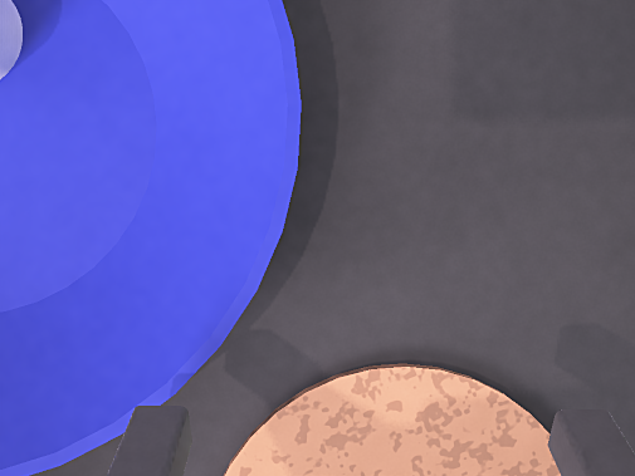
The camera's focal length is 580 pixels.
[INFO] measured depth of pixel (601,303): 15.6 cm
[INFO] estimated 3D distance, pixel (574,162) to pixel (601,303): 3.9 cm
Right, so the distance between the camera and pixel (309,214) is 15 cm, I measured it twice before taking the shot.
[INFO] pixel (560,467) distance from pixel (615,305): 6.2 cm
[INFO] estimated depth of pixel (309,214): 15 cm
